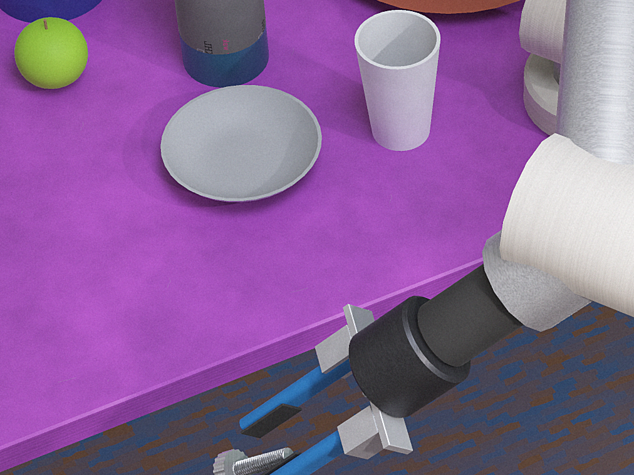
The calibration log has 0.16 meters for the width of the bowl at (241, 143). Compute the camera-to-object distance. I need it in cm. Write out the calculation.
Actual span = 16.0 cm (given)
Edge pixels: (161, 143), (321, 143)
Span in pixels = 321 - 161 = 160 px
Focal length ≈ 2250 px
Distance from the camera = focal length * actual span / span in pixels = 2250 * 16.0 / 160 = 225.0 cm
